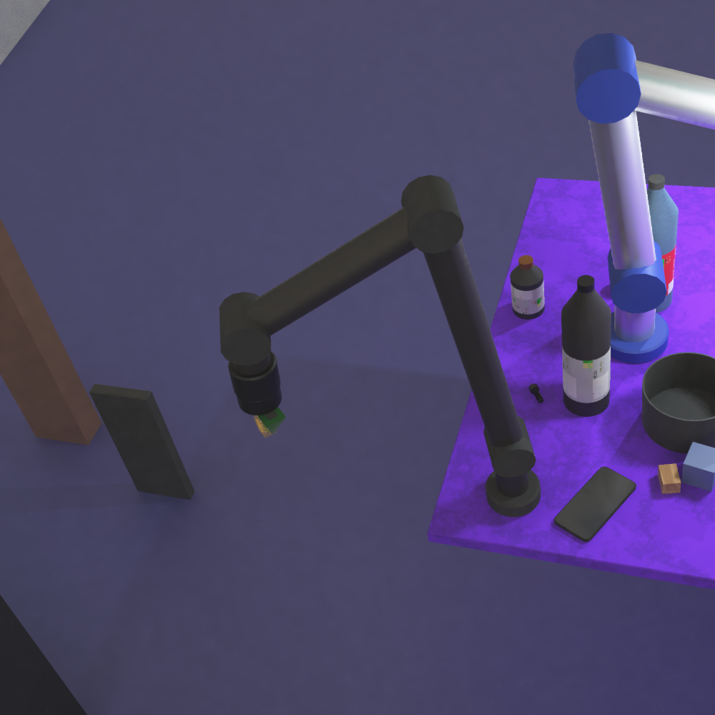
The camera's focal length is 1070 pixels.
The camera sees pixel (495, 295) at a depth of 12 feet.
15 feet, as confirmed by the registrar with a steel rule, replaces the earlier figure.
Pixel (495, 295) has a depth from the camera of 15 feet.
